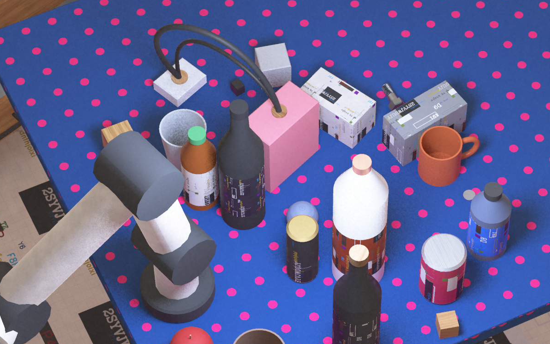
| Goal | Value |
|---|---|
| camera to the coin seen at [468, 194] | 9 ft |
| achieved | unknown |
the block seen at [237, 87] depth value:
12 ft
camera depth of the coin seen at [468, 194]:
12 ft
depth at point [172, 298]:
11 ft
